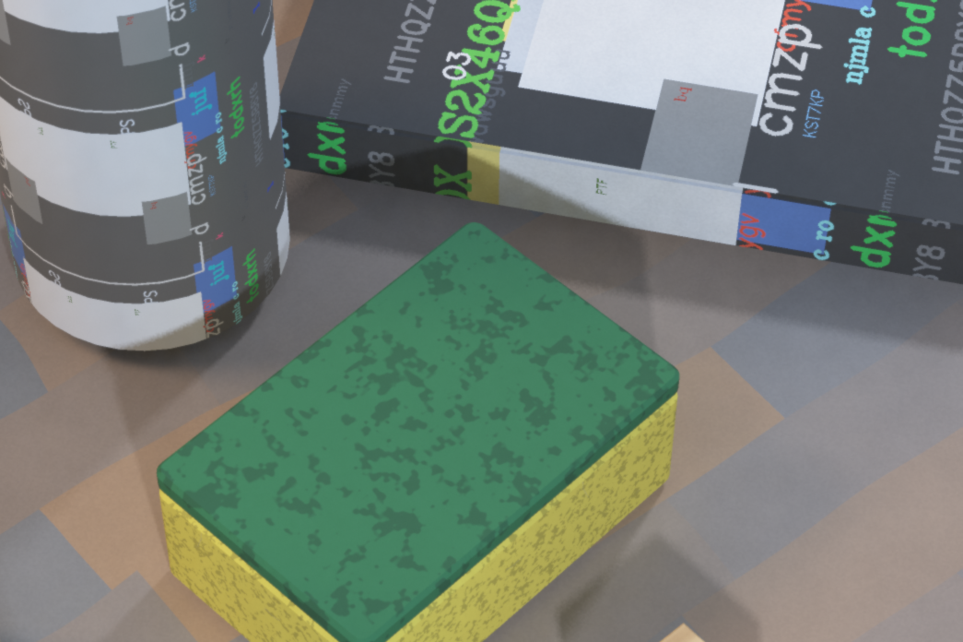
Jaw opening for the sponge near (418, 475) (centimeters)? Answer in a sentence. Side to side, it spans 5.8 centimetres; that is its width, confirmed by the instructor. Width-wise, the sponge near (418, 475) comes in at 5.8 centimetres.
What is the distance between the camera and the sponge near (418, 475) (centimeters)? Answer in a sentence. The camera is separated from the sponge near (418, 475) by 47.7 centimetres.
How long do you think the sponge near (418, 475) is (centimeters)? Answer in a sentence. The true length of the sponge near (418, 475), not its pixel size, is 8.4 centimetres.
